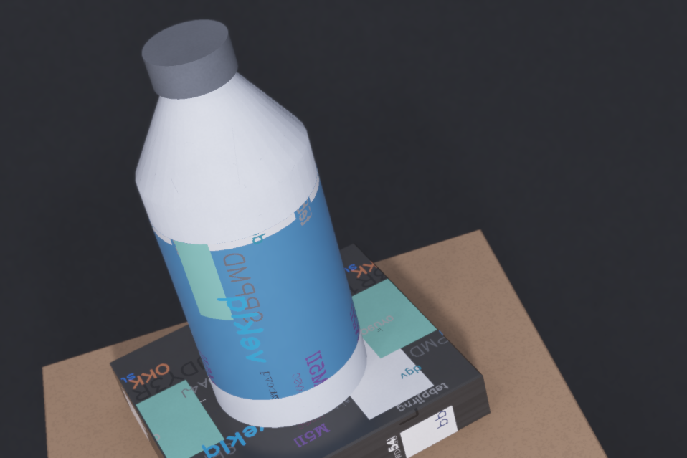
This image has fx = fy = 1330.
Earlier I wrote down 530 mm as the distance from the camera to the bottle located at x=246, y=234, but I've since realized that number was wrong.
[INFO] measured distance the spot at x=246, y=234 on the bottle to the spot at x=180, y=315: 442 mm
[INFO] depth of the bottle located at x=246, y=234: 456 mm
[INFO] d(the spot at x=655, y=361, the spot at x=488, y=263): 208 mm
